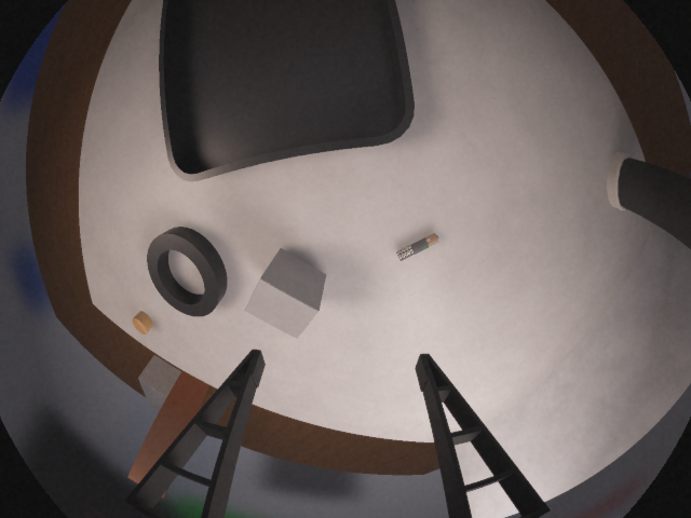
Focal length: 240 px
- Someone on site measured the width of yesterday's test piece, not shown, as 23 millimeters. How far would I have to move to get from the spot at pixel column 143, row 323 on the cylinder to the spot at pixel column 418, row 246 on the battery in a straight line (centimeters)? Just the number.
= 43.6
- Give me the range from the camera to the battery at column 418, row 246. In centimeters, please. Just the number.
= 22.4
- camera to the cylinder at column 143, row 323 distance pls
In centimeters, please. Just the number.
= 28.6
